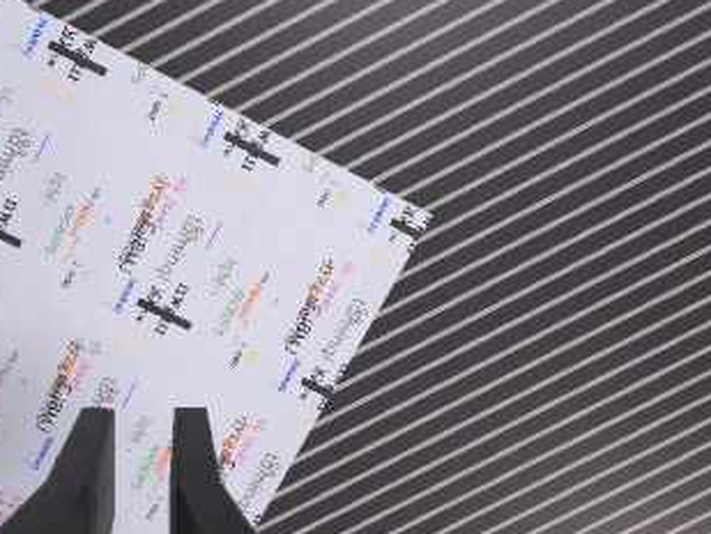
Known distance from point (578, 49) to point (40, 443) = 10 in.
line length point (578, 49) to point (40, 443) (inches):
10
